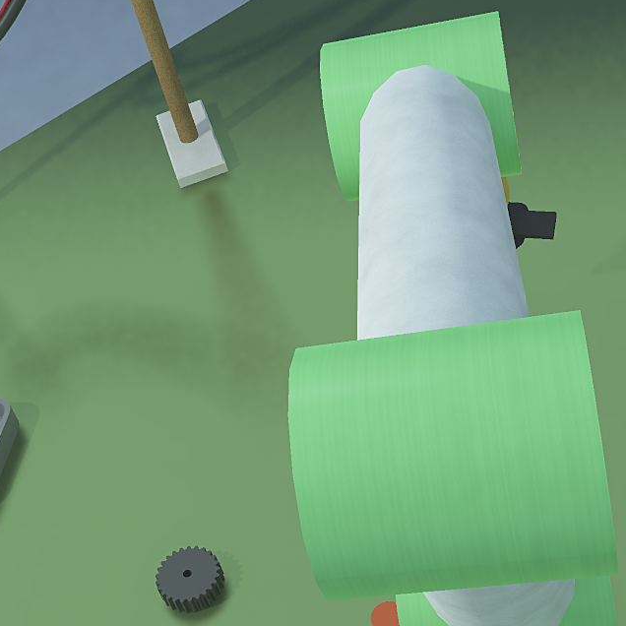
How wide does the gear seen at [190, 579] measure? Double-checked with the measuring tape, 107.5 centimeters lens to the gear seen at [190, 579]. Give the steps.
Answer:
Distance ≈ 107.5 cm, as given
Edge pixels: (161, 594), (220, 564)
Apparent span = sqrt((220 - 161)^2 + (594 - 564)^2) = 66 px
Focal length ≈ 1440 px
Actual span = distance * apparent span / focal length = 107.5 * 66 / 1440 = 4.9 cm
